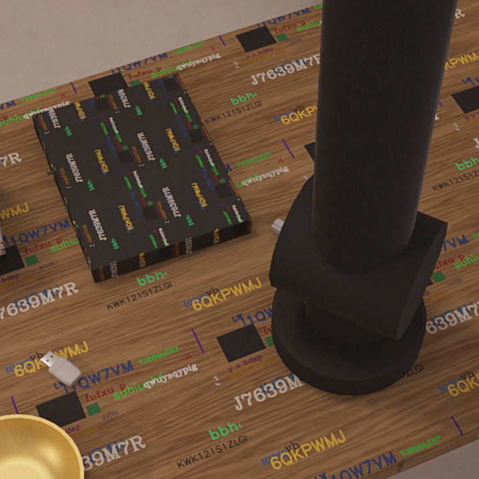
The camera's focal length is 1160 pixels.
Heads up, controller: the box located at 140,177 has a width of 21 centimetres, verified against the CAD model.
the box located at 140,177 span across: 21 centimetres.
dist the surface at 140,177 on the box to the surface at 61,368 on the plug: 27.9 centimetres.
